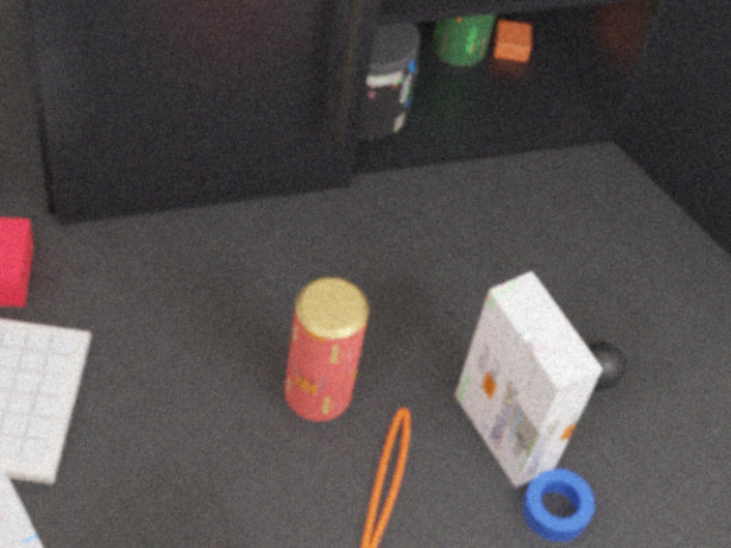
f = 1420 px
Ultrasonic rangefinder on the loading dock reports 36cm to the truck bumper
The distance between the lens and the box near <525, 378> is 103.5cm.
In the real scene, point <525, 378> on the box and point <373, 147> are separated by 33.6cm, point to point.
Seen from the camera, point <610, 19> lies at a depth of 128.8cm.
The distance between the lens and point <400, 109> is 127.1cm.
